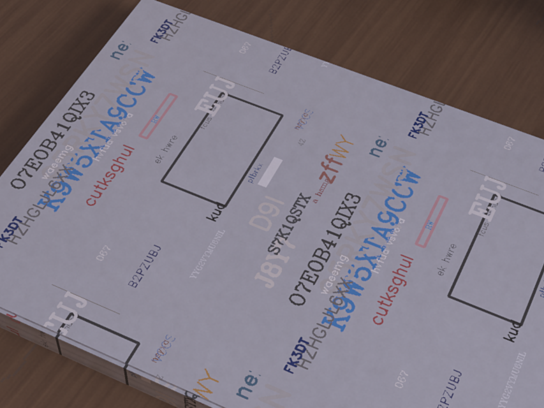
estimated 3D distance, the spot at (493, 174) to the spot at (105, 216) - 4.4 in
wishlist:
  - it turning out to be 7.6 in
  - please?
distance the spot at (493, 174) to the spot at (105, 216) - 4.4 in
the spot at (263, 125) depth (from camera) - 13.3 in
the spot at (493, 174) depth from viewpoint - 13 in
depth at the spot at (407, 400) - 11.2 in
